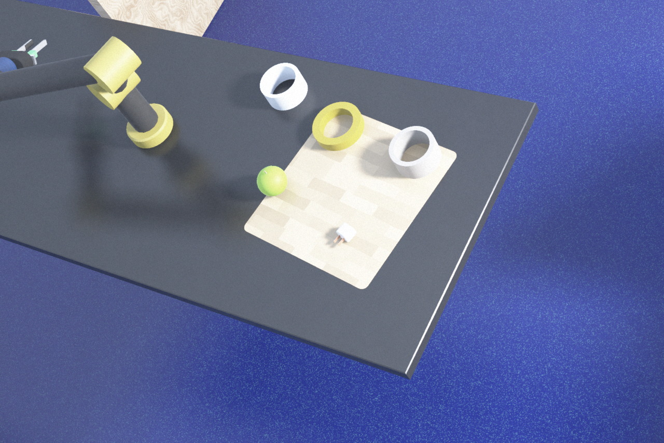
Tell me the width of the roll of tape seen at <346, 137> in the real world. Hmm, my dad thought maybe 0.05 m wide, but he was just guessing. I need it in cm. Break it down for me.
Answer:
Depth ≈ 261.1 cm
Edges: (316, 140), (359, 112)
Size in pixels = √((359 - 316)² + (140 - 112)²) = 51 px
Focal length ≈ 1240 px
Physical size = depth × size in pixels / focal length = 261.1 × 51 / 1240 = 10.7 cm
